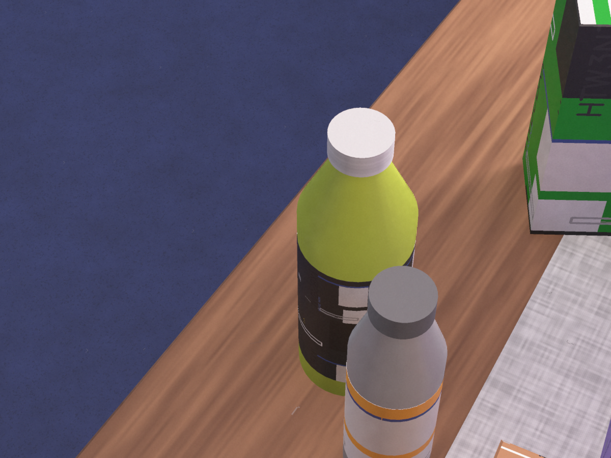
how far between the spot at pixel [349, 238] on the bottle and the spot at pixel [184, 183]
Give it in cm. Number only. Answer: 110.5
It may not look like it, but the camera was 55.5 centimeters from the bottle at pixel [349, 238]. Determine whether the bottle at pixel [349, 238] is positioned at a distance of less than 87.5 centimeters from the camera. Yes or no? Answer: Yes
